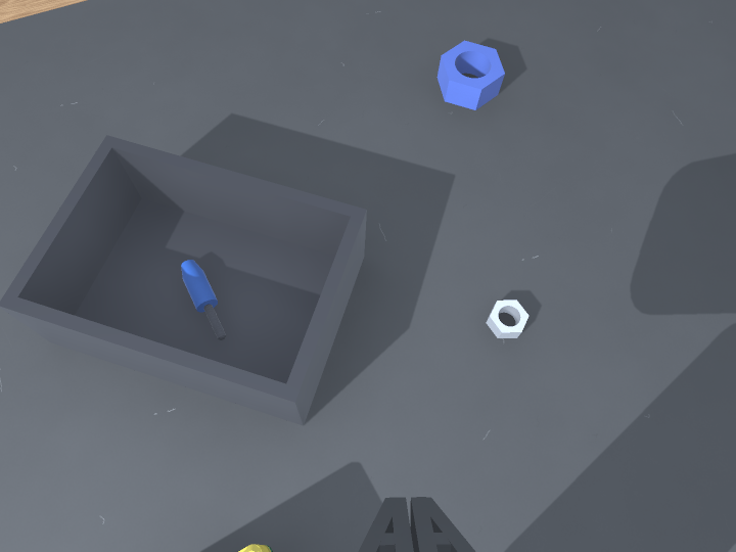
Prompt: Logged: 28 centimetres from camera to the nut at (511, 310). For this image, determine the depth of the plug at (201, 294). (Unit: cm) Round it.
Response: Around 27 centimetres.

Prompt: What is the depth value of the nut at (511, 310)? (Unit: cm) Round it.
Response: 28 centimetres.

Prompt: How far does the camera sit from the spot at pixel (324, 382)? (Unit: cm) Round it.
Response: Around 27 centimetres.

